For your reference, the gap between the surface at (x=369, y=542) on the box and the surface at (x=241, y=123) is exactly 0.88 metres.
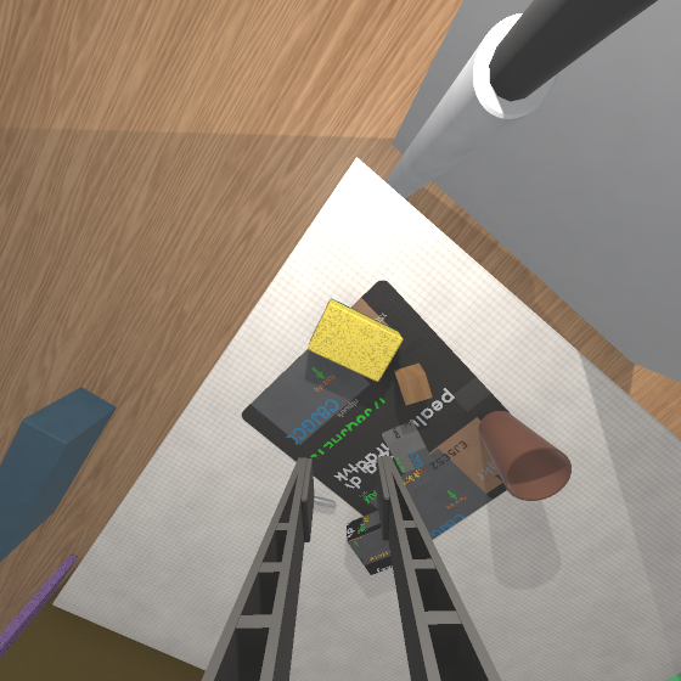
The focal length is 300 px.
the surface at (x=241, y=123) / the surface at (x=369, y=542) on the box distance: 0.88 metres
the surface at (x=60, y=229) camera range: 0.788 metres
